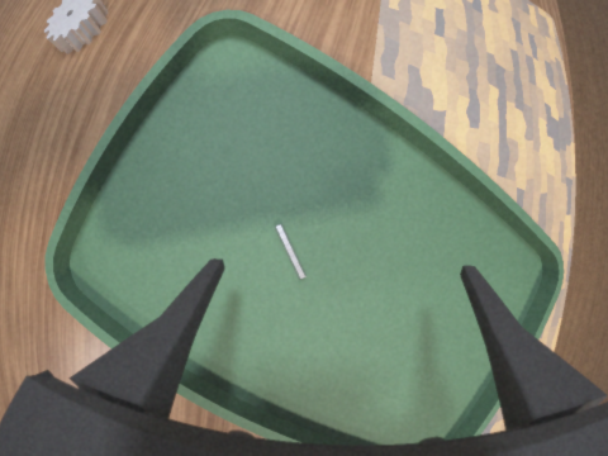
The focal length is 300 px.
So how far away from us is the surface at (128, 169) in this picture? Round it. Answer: 16 cm
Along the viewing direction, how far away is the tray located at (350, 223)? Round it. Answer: 17 cm
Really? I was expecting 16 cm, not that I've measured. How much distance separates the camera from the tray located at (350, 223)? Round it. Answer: 17 cm
